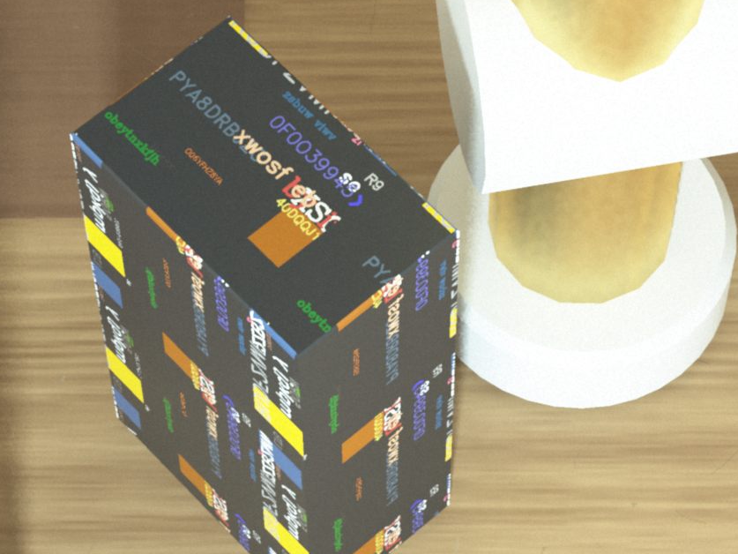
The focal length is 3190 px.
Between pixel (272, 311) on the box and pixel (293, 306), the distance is 0.6 cm.
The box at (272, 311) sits 86.1 cm from the camera.
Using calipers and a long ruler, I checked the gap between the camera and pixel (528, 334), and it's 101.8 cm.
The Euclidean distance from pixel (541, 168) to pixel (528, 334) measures 10.6 cm.
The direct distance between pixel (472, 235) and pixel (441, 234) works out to 16.4 cm.
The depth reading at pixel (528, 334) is 101.8 cm.
